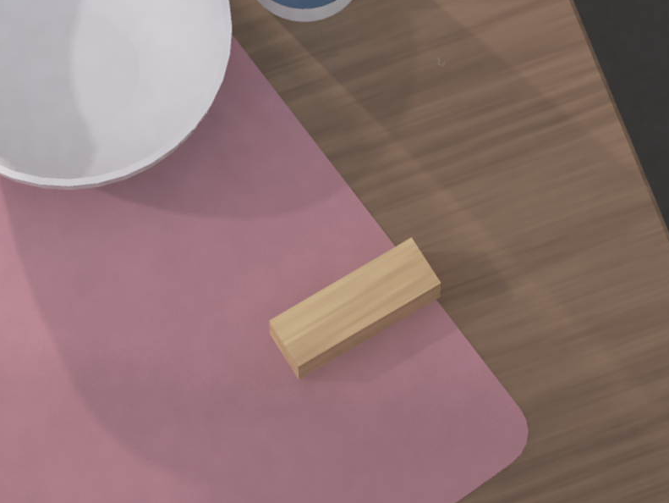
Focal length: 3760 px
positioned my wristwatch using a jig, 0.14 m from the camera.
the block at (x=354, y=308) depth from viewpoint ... 1.55 m.
